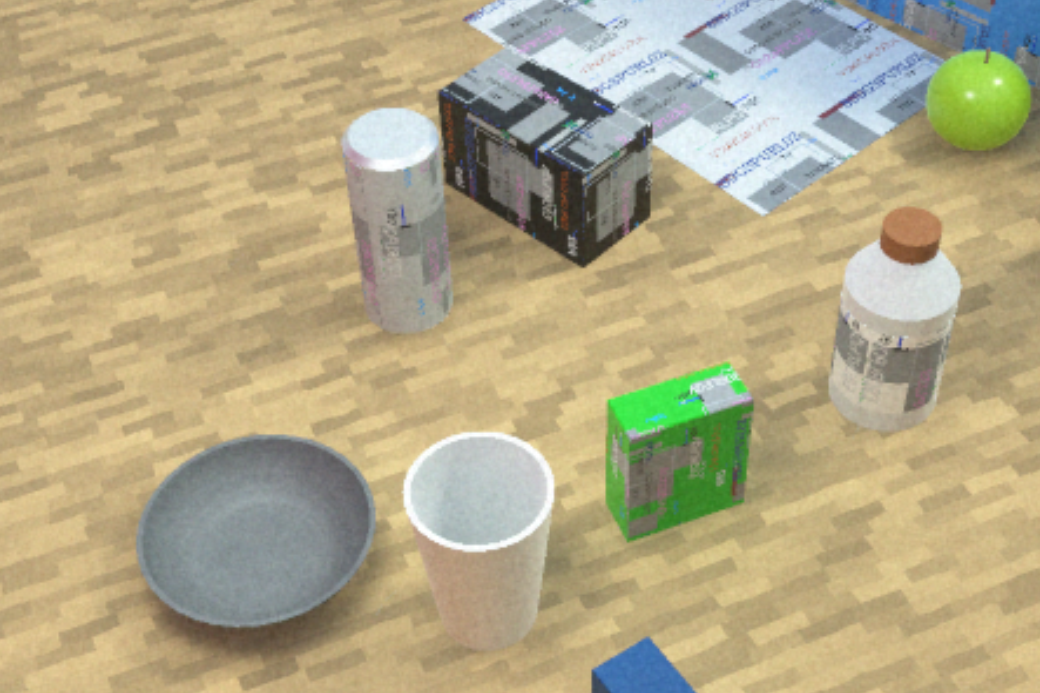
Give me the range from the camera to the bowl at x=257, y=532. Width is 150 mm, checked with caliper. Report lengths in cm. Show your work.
True size = 15.0 cm, as given
Edge pixels: (137, 532), (372, 532)
Apparent size = 372 - 137 = 235 px
Focal length ≈ 1630 px
Depth = focal length × true size / apparent size = 1630 × 15.0 / 235 = 104.0 cm
